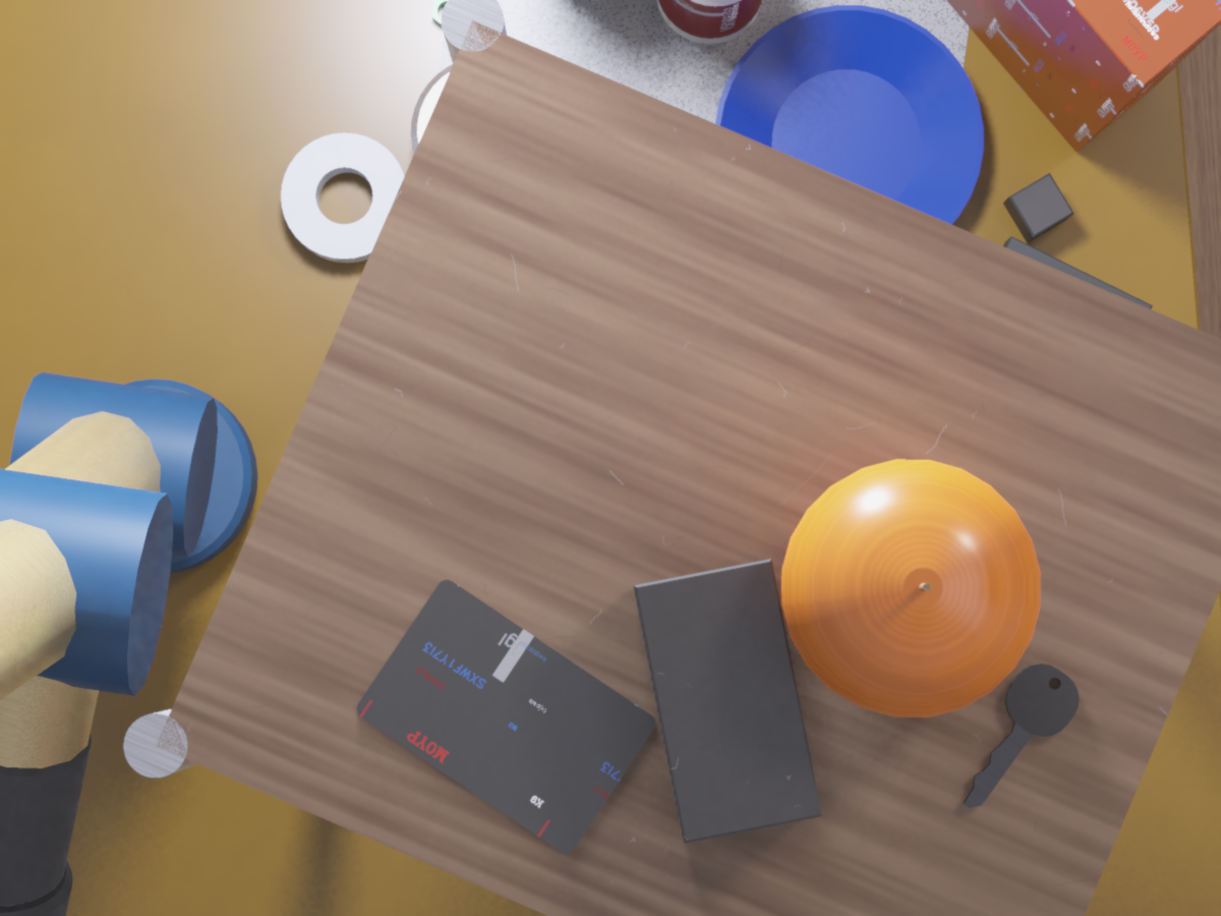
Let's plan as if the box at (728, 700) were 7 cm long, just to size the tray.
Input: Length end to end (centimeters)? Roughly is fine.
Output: 8 cm end to end.
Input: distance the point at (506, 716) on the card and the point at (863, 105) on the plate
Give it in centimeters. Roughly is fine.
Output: Roughly 72 cm.
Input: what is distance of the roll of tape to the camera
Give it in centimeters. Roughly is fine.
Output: About 156 cm.
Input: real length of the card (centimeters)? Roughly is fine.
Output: around 9 cm
